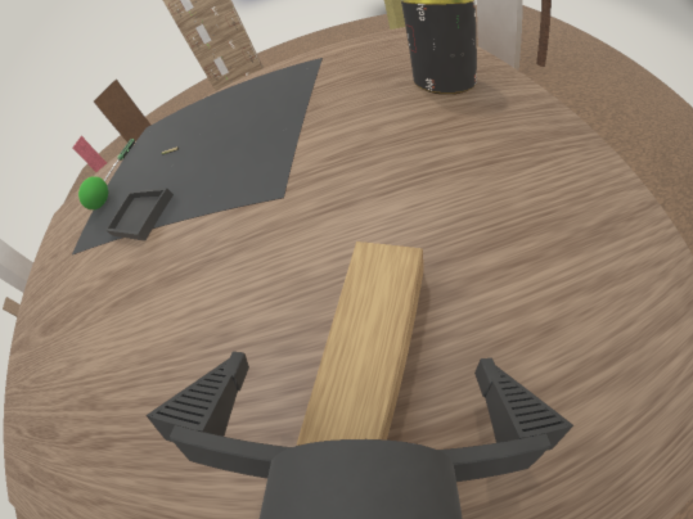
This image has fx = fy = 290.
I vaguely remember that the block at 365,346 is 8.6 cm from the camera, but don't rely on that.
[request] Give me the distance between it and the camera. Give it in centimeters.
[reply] 13.2 cm.
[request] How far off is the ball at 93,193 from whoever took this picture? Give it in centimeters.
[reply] 33.3 cm.
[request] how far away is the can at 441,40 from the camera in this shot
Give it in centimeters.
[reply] 21.3 cm.
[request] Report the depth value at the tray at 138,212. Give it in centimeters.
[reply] 30.3 cm.
